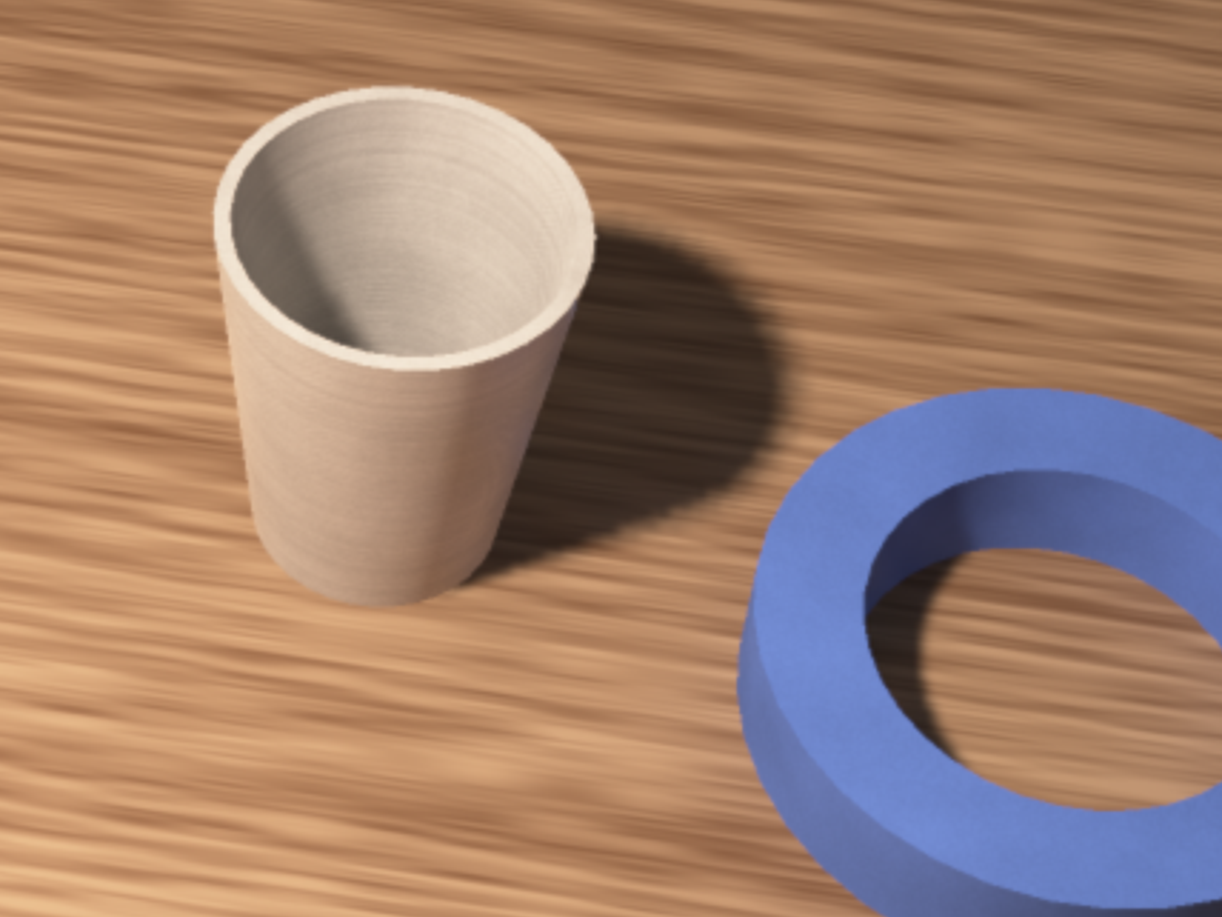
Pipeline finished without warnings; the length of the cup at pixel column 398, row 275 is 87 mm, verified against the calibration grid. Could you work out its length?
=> 87 mm.
